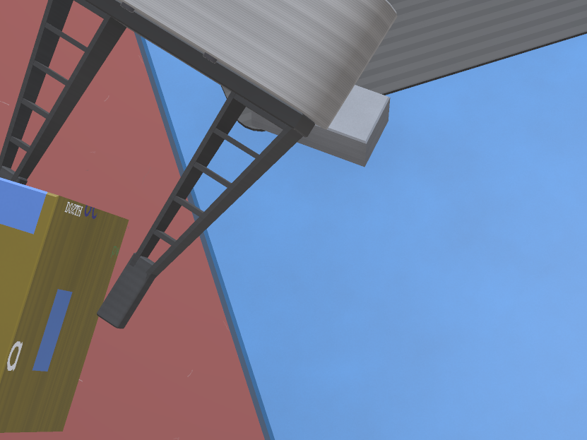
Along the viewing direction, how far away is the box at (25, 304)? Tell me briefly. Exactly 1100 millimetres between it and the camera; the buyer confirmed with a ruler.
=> The depth is 1100 millimetres.
